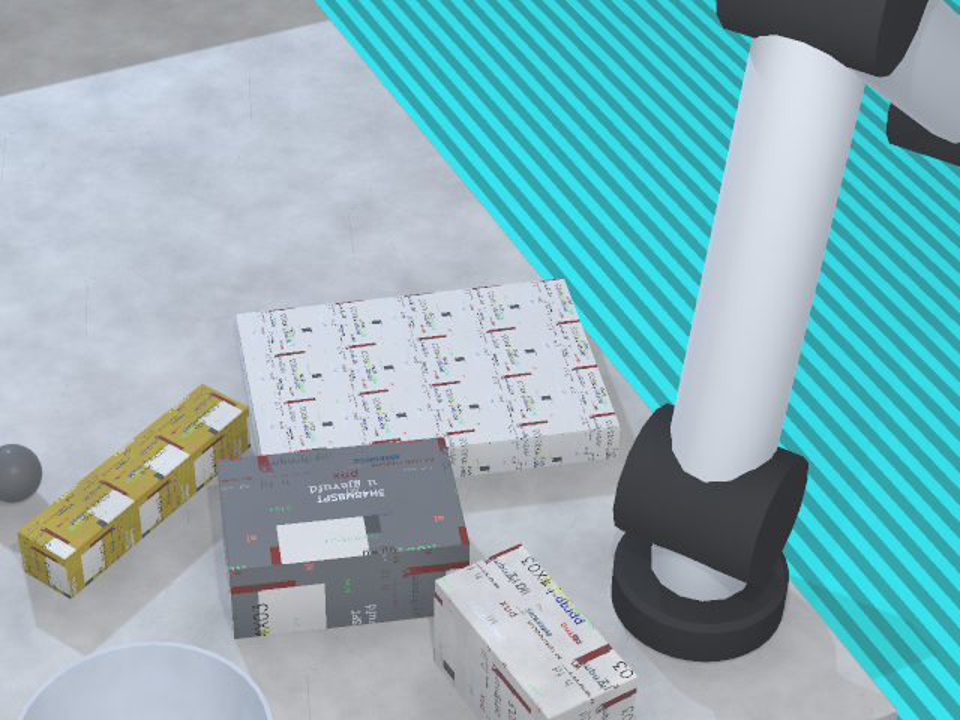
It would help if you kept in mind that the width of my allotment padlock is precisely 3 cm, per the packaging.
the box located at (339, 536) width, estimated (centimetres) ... 15
